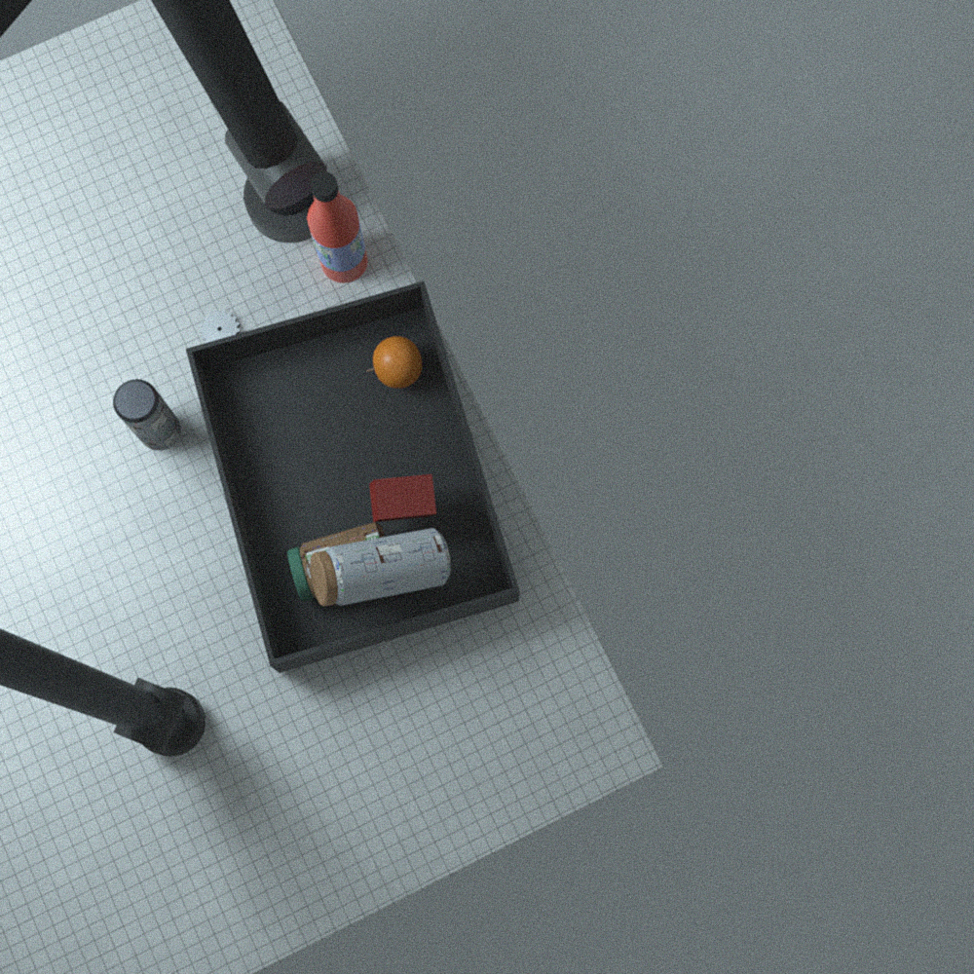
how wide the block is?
Approx. 0.05 metres.
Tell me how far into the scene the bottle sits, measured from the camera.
Approx. 1.76 metres.
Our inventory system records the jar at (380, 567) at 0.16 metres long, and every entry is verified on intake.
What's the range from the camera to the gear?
Approx. 1.92 metres.
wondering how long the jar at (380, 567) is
0.16 metres.
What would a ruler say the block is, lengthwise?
Approx. 0.07 metres.
